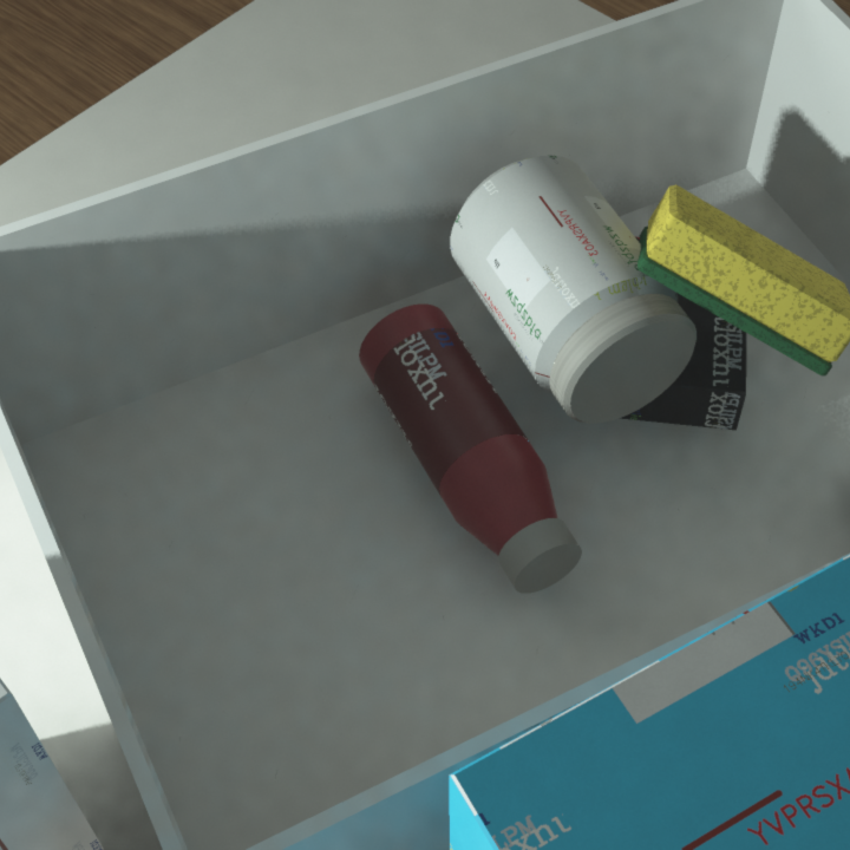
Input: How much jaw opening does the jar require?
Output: 6.4 centimetres
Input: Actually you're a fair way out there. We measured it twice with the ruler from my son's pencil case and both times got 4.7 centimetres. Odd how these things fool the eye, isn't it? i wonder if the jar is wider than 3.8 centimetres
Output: yes
